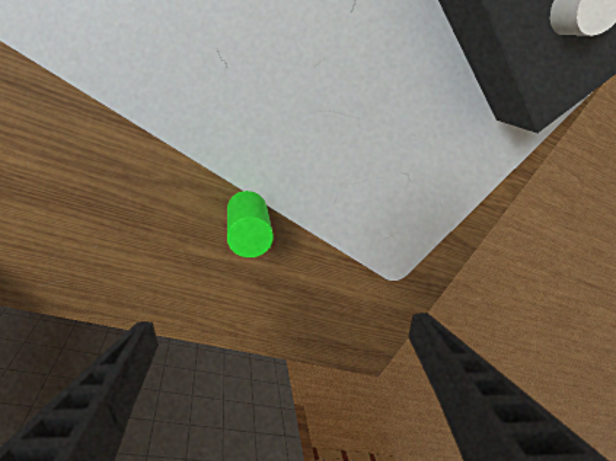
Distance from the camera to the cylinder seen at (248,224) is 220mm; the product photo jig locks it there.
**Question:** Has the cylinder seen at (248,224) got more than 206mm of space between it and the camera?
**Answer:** yes

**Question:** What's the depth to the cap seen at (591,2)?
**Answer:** roughly 188mm

